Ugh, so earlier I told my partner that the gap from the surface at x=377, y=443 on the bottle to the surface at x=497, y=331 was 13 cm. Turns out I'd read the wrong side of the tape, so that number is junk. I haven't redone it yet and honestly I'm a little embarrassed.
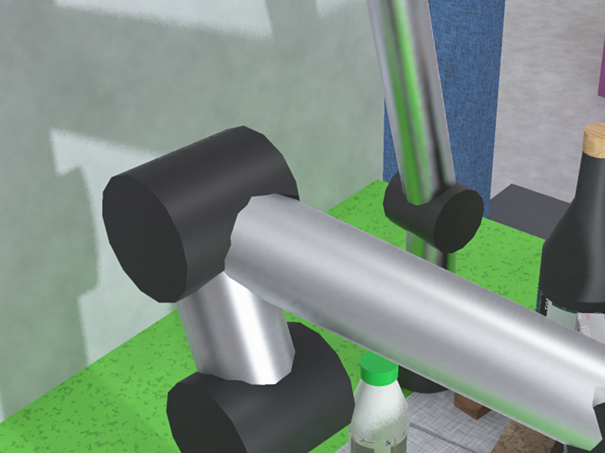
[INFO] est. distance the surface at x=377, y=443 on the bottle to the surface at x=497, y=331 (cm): 25
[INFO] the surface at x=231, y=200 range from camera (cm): 69
